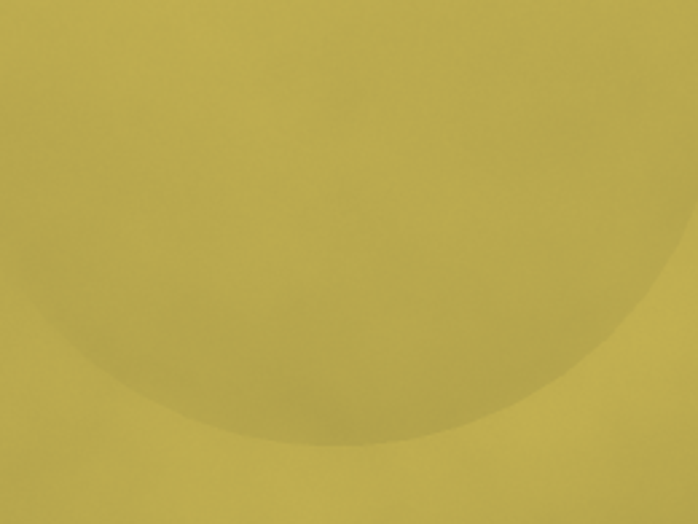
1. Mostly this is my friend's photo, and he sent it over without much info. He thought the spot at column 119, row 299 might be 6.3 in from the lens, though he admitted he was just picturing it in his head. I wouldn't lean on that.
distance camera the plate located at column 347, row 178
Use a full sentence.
The distance between the lens and the plate located at column 347, row 178 is 6.7 in.
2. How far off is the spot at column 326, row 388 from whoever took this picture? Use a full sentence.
The distance between the lens and the spot at column 326, row 388 is 7.5 in.
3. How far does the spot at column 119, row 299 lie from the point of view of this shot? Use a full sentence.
The depth at the spot at column 119, row 299 is 7.1 in.
